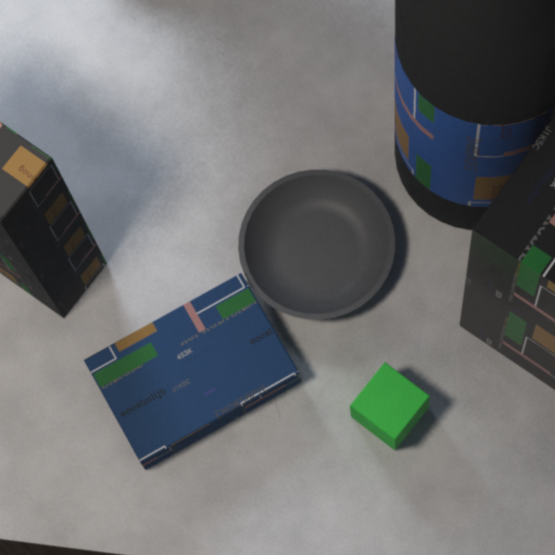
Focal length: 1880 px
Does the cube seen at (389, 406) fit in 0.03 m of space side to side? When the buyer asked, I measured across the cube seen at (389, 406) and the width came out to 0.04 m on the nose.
no

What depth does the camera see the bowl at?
1.26 m

